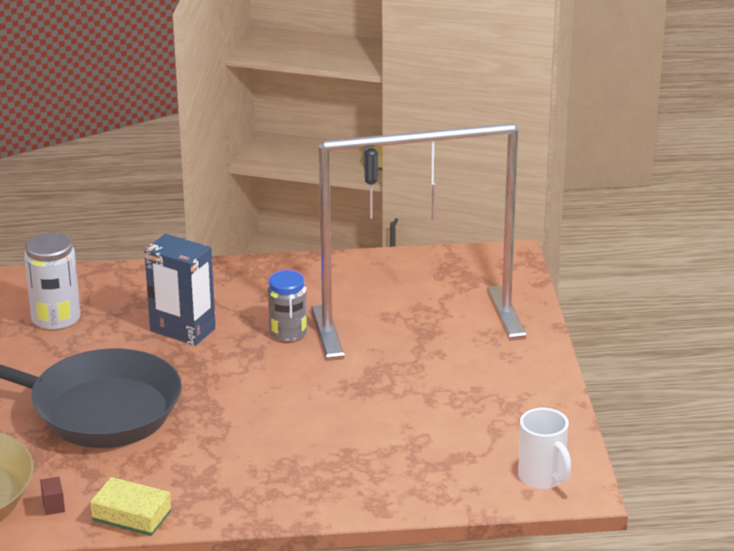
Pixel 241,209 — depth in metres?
about 4.16 m
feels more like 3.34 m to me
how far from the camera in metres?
about 4.16 m
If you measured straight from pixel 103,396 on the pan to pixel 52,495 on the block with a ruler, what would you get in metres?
about 0.31 m
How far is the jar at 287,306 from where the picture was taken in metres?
about 3.3 m
